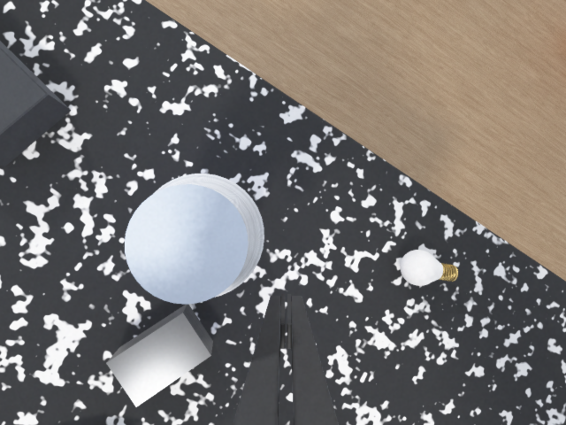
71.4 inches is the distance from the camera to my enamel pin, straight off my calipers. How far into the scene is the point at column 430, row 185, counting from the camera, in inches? approximately 47.6 inches
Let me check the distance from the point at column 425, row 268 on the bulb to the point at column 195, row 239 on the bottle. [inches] approximately 7.3 inches
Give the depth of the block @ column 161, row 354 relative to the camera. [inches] approximately 7.9 inches
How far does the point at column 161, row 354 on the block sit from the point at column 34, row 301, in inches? approximately 3.5 inches
